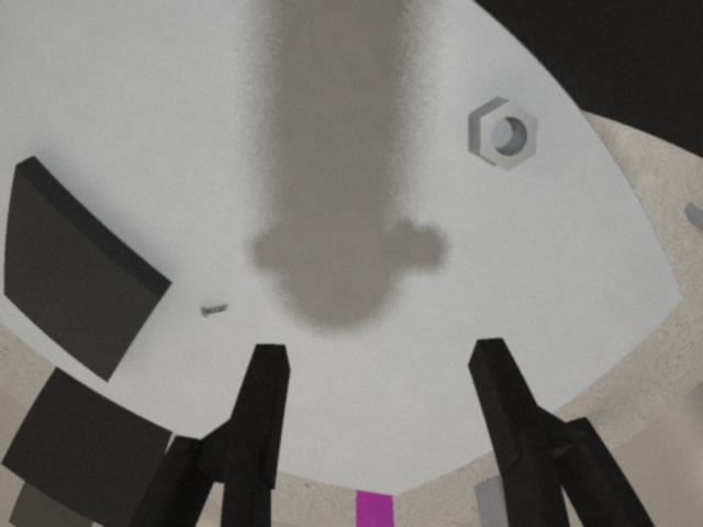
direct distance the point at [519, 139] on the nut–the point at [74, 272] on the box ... 36.9cm
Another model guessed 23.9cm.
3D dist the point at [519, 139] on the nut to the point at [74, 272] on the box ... 36.9cm
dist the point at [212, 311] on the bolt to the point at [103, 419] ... 190.1cm
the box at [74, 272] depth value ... 22.2cm
